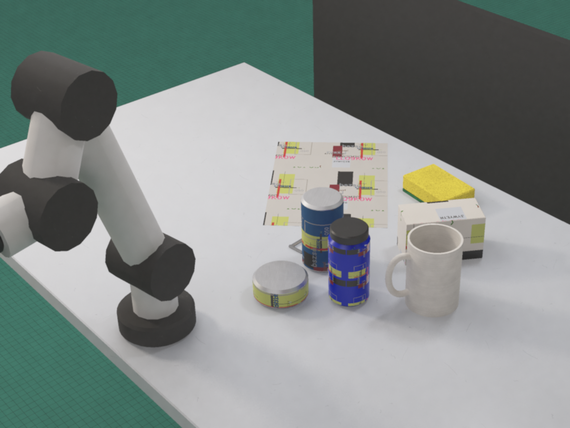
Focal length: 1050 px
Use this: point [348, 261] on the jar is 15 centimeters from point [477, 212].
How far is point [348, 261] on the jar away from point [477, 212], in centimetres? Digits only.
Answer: 15
